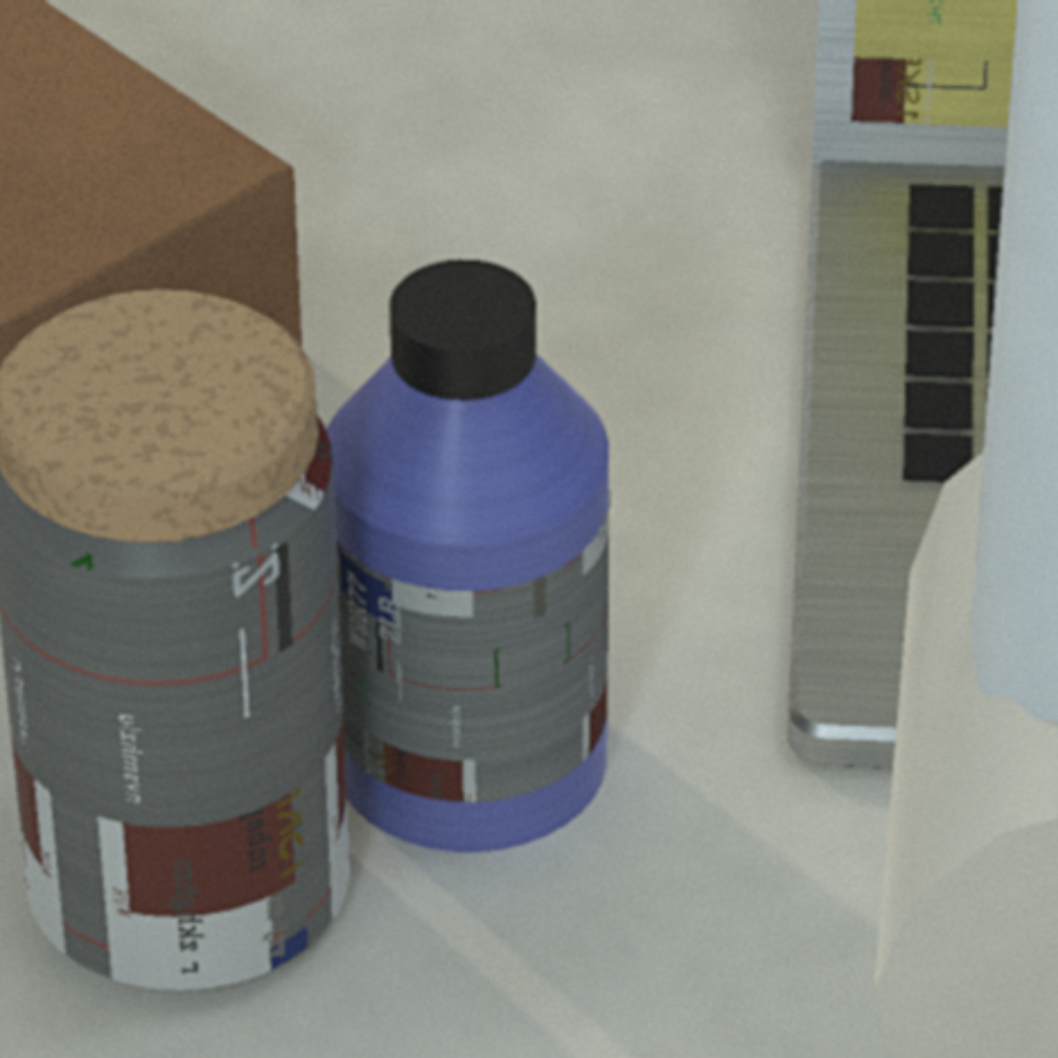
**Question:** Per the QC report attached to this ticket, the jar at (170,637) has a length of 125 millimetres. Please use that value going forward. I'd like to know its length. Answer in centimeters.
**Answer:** 12.5cm

